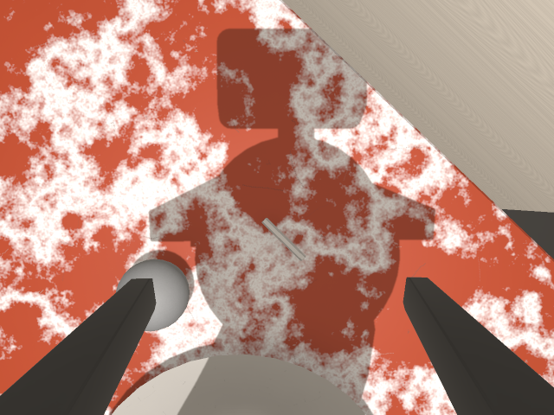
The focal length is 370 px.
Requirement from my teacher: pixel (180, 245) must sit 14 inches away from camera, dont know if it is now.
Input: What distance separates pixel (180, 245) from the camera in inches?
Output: 10.2
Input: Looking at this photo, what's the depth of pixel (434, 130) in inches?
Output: 32.1
